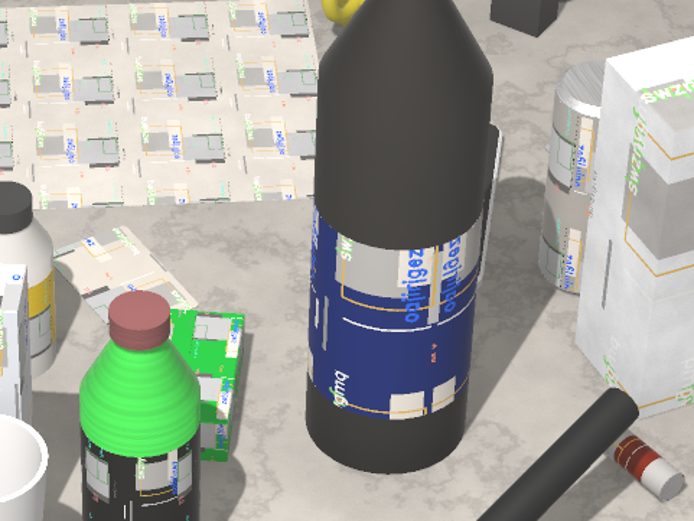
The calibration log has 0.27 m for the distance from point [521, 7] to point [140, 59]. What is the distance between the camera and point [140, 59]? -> The camera sees point [140, 59] at a depth of 2.15 m.
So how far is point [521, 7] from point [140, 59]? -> The 3D distance between point [521, 7] and point [140, 59] comes to 0.27 m.
